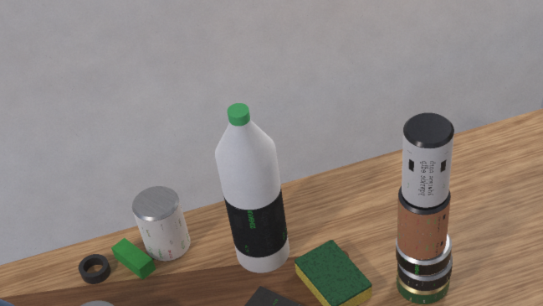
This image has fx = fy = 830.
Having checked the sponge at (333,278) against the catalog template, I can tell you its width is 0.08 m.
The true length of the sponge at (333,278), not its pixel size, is 0.12 m.
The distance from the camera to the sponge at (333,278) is 1.32 m.
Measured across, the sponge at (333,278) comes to 0.08 m.
